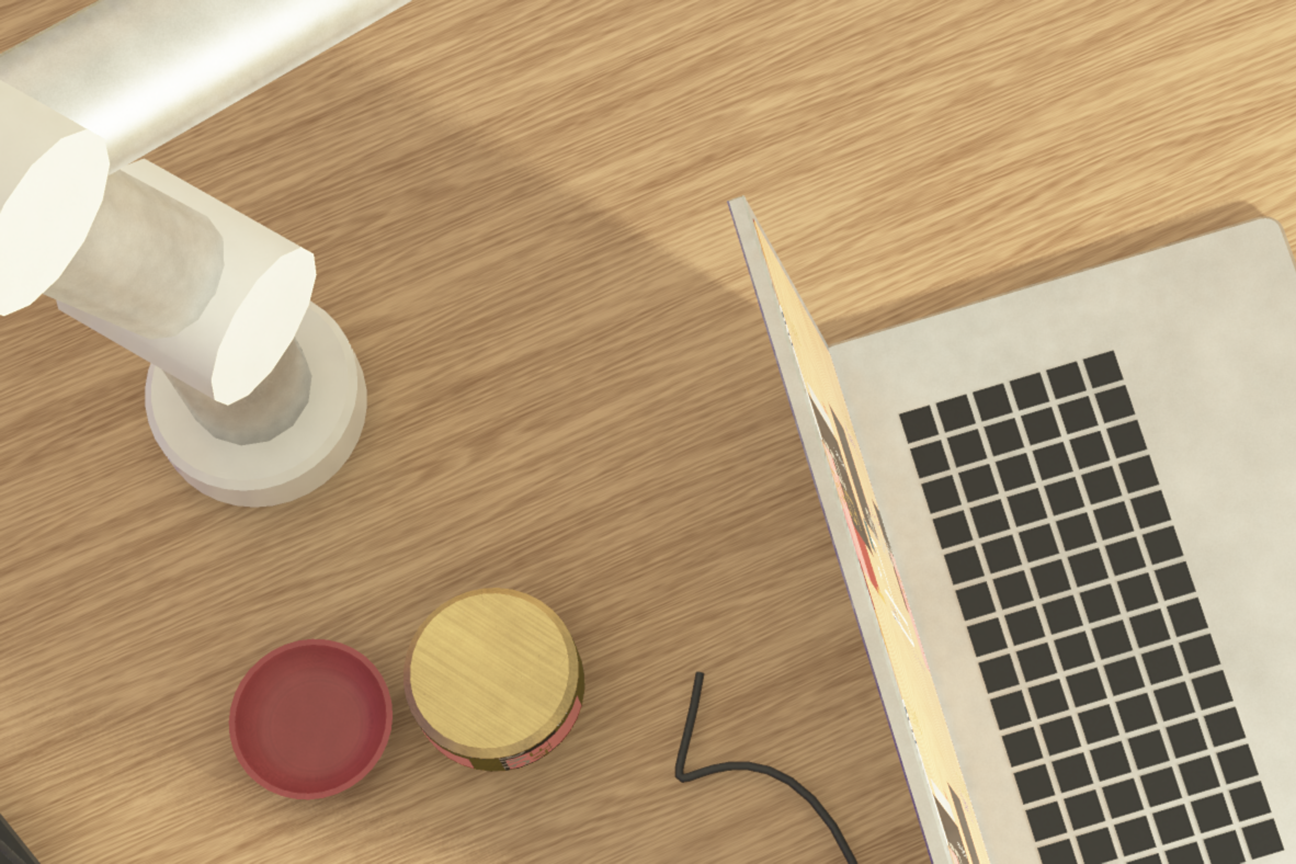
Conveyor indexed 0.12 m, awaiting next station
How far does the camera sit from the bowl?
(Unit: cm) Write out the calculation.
True span ≈ 7.9 cm
Endpoints: (229, 719), (391, 719)
Span in pixels = 391 - 229 = 162 px
Focal length ≈ 3780 px
Depth = focal length * true span / span in pixels = 3780 * 7.9 / 162 = 184.3 cm
